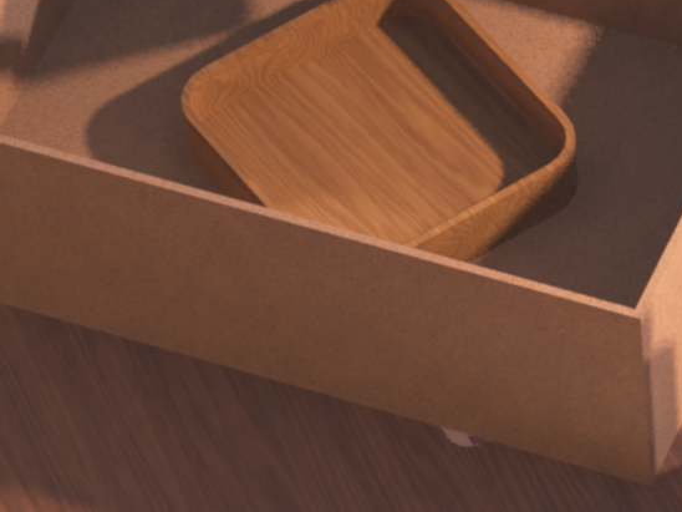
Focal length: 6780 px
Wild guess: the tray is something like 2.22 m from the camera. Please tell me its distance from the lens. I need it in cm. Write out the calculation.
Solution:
Actual span: about 14.7 cm
Endpoints: (260, 205), (519, 67)
Span in the image = sqrt((519 - 260)^2 + (205 - 67)^2) = 293 px
Distance = focal length * actual span / span in the image = 6780 * 14.7 / 293 = 340.2 cm
